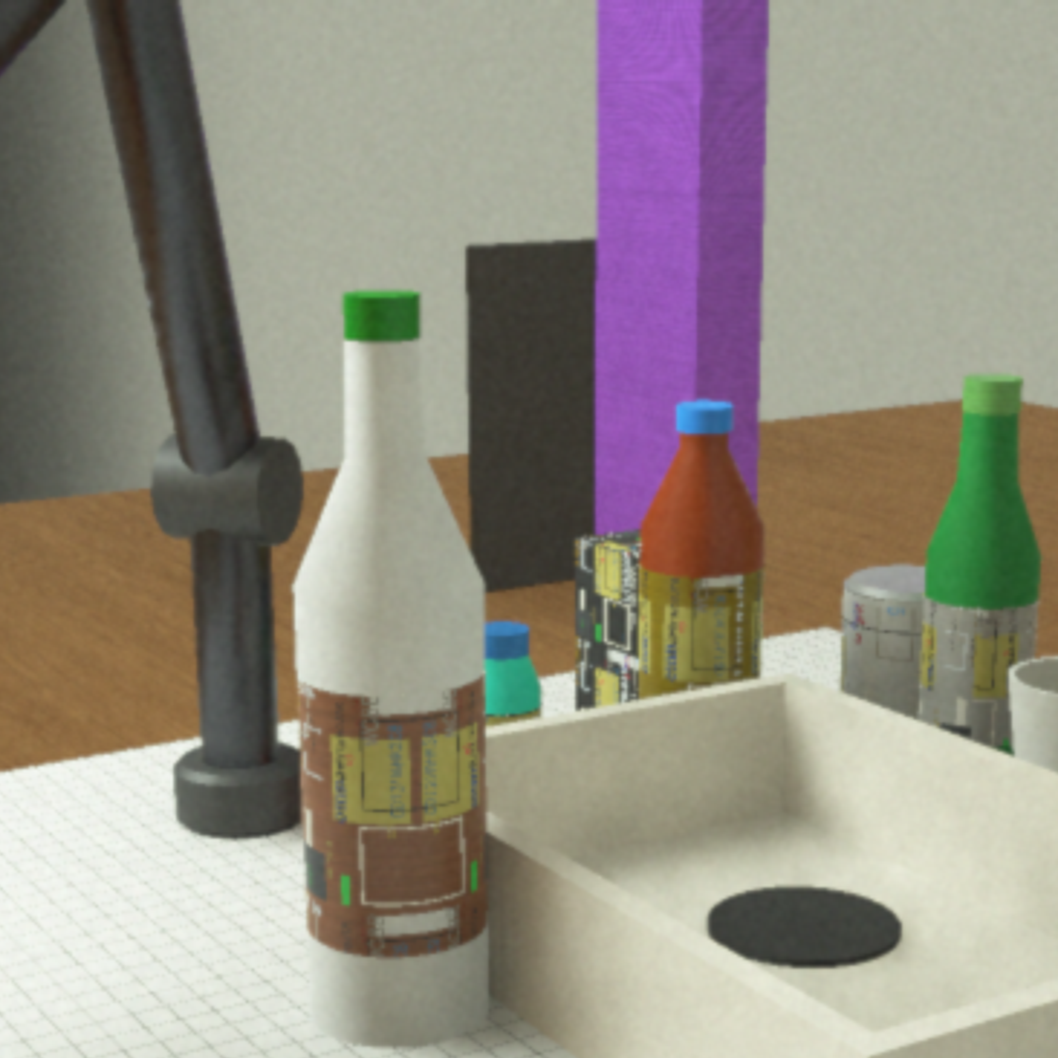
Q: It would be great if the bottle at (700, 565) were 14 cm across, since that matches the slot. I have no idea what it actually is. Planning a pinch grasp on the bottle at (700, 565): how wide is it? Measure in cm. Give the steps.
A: Depth ≈ 112.2 cm
Edges: (640, 550), (761, 550)
Apparent span = 761 − 640 = 121 px
Focal length ≈ 2110 px
Physical span = depth × apparent span ÷ focal length = 112.2 × 121 ÷ 2110 = 6.4 cm
